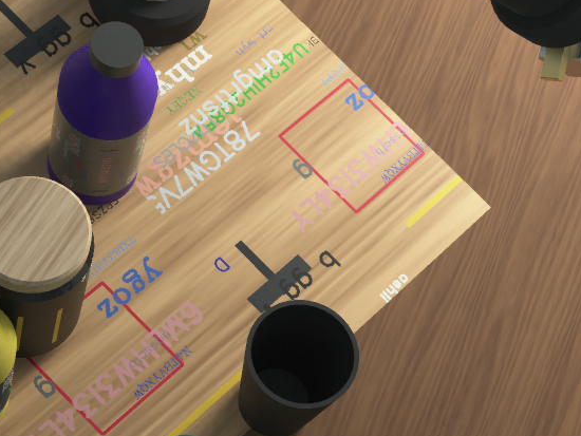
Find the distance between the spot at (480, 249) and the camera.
121.3 centimeters

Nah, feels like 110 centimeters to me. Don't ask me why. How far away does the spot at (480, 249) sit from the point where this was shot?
121.3 centimeters

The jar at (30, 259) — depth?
102.1 centimeters

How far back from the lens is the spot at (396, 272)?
119.4 centimeters

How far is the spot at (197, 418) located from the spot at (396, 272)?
17 centimeters

